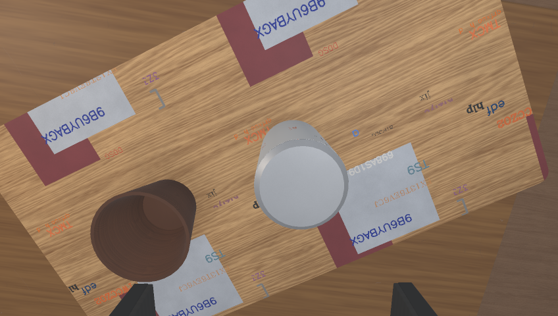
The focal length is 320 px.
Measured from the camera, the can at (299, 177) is 21.7 cm away.
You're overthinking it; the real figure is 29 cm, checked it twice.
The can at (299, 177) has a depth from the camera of 29 cm.
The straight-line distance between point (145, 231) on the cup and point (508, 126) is 52.9 cm.
